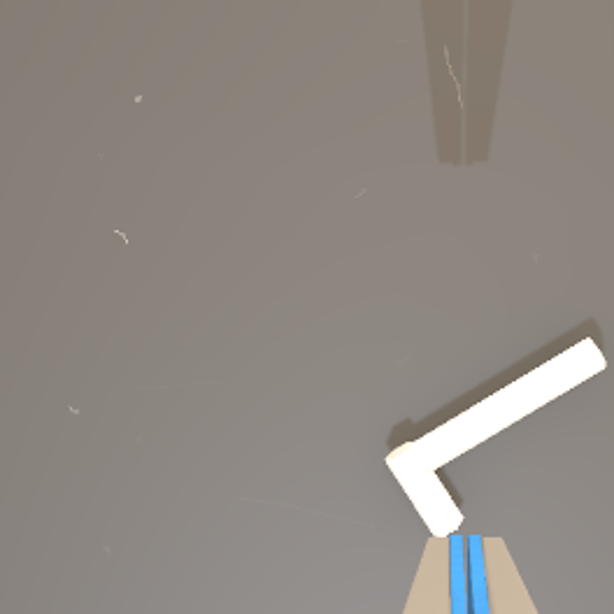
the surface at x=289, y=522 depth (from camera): 8.3 inches
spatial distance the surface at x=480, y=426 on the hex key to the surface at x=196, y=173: 3.8 inches
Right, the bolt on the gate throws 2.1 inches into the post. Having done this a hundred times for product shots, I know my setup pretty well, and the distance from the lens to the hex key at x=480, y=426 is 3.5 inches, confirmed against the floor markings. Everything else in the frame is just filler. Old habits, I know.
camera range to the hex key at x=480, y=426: 3.5 inches
